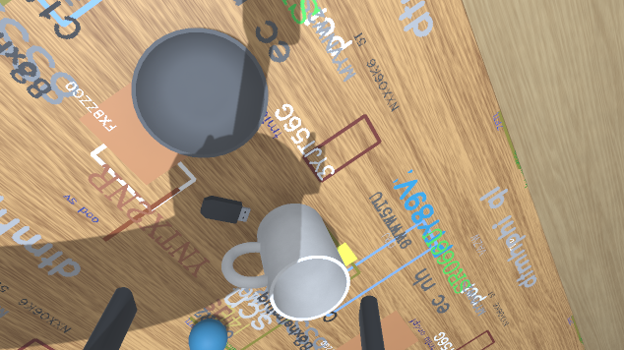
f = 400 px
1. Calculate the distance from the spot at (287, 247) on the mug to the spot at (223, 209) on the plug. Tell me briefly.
Around 7.6 centimeters.
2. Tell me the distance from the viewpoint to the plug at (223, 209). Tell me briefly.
37.2 centimeters from the camera.
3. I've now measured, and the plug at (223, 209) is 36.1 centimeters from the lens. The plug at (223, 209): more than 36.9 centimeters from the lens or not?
No
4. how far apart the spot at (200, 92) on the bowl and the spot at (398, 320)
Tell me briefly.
35.8 centimeters
